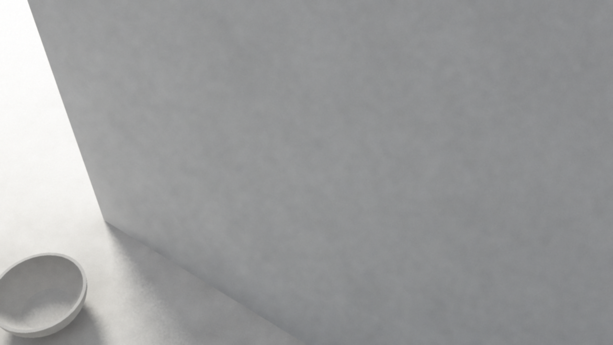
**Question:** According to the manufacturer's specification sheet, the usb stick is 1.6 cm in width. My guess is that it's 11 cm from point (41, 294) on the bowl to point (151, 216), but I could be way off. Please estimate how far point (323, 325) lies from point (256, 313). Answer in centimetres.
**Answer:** The segment joining point (323, 325) and point (256, 313) has a length of 8.9 cm.

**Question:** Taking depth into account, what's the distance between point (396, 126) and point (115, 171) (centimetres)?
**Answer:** Between point (396, 126) and point (115, 171), the distance is 33.9 cm.

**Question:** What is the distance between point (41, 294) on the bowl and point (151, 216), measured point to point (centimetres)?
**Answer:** Taking depth into account, point (41, 294) on the bowl and point (151, 216) are 12.7 cm apart.

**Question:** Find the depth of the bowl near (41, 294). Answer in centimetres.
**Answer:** The bowl near (41, 294) is at a depth of 67.4 cm.

